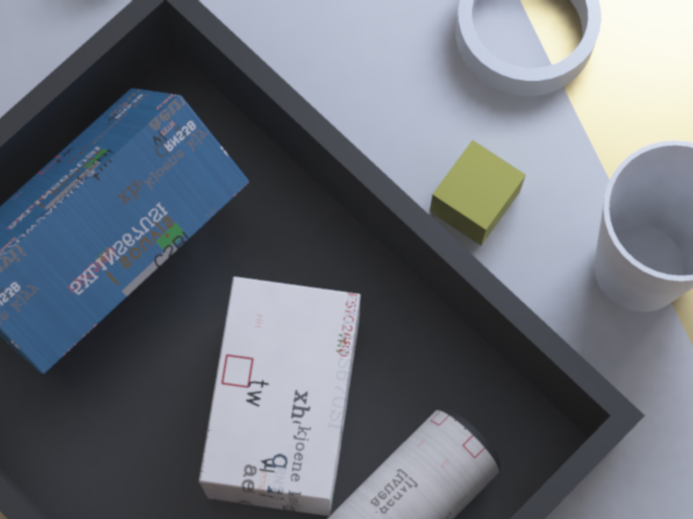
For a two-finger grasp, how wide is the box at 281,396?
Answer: 7.7 cm
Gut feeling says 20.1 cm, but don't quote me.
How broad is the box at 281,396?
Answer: 7.7 cm
